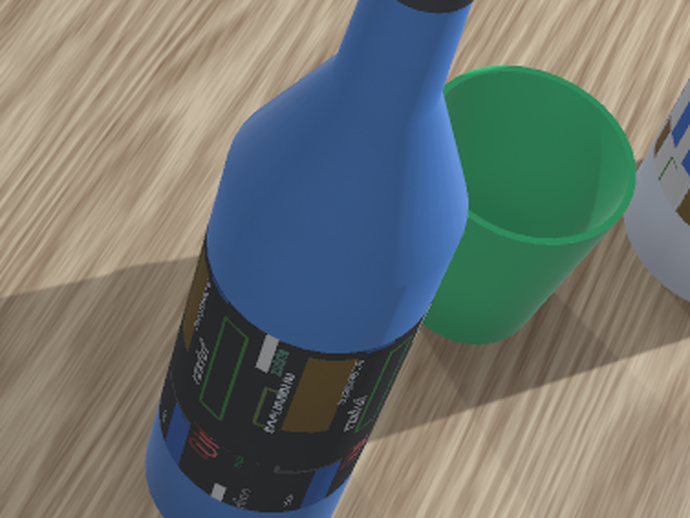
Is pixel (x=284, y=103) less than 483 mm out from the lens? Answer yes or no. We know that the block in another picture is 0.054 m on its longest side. no
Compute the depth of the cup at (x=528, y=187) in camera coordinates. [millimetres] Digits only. 803
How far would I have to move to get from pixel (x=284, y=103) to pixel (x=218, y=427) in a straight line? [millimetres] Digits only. 135
